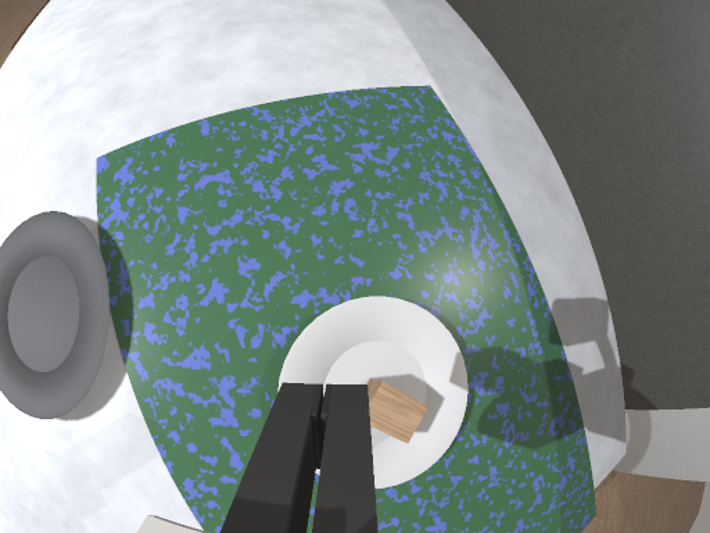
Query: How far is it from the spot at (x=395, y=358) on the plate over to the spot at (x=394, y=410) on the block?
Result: Estimated: 45 mm.
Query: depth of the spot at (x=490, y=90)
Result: Its depth is about 366 mm.
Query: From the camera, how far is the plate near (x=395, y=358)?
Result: About 222 mm from the camera.
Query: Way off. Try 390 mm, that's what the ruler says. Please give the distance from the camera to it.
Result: No need to estimate: it's 390 mm.
